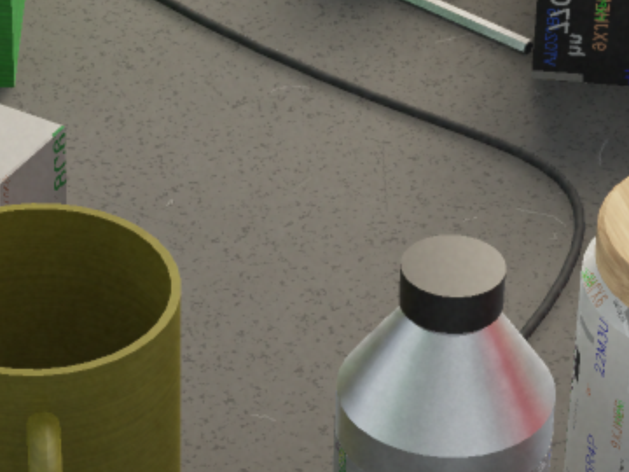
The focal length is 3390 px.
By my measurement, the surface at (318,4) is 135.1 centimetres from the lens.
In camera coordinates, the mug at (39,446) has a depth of 98.9 centimetres.
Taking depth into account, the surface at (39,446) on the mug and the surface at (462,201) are 29.6 centimetres apart.
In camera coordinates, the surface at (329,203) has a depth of 123.9 centimetres.
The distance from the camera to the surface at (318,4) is 135.1 centimetres.
